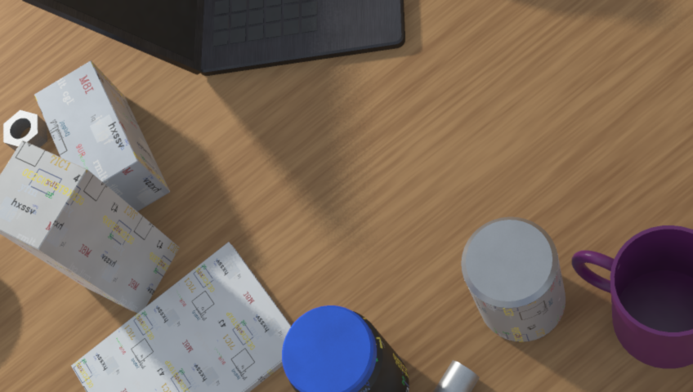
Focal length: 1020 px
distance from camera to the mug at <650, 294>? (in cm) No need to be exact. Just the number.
85
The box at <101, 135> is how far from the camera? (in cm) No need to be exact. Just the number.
96
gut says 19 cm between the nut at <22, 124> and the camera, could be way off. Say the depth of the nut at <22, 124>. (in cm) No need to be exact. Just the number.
107
